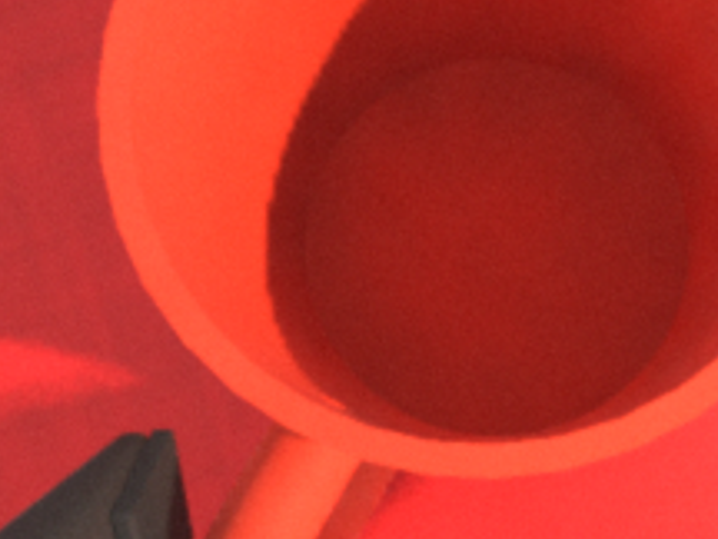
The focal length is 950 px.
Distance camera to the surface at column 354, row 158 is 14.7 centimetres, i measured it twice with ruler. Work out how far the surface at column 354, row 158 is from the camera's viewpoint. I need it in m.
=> 0.147
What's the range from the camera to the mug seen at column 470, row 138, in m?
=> 0.145
